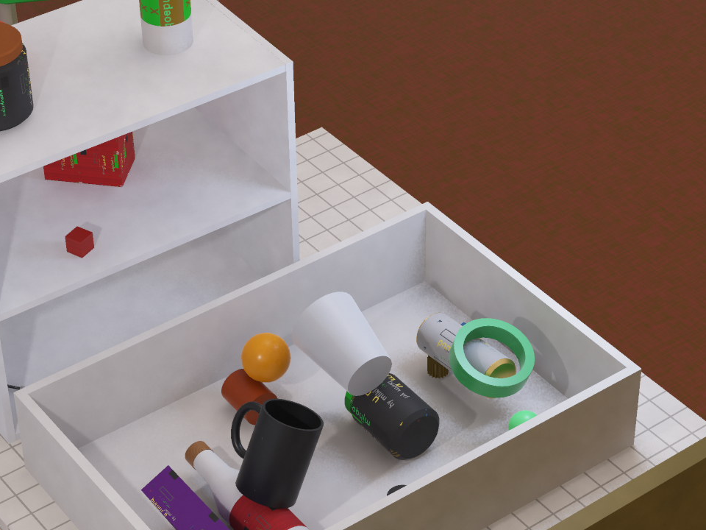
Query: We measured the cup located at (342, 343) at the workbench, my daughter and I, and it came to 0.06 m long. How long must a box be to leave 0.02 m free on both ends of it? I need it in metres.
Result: 0.1
